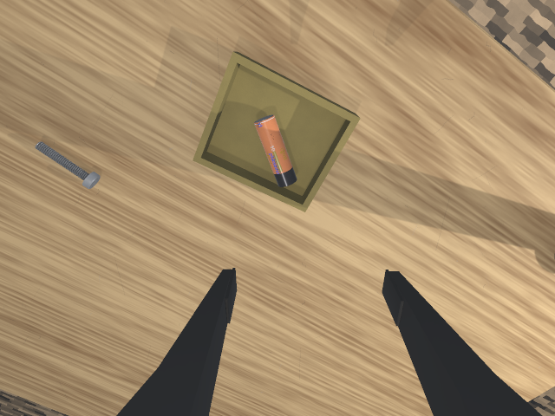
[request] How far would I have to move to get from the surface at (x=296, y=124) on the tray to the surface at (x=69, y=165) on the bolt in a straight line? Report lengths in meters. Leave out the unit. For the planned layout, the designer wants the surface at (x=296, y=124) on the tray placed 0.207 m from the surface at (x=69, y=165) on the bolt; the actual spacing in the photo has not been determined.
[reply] 0.246
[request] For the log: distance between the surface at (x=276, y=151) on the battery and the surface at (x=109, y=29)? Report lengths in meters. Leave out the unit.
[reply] 0.189
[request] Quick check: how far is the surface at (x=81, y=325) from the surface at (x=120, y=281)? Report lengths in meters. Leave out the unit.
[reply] 0.115
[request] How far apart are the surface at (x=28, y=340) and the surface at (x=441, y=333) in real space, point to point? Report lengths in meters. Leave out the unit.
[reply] 0.602
